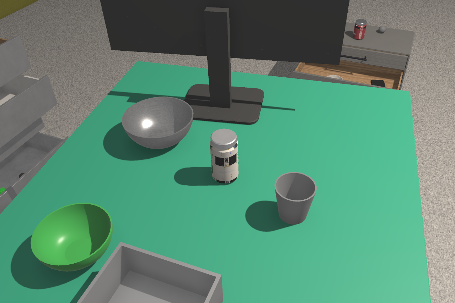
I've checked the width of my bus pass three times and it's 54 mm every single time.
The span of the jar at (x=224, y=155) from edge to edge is 58 mm.
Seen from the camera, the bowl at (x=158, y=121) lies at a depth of 1105 mm.
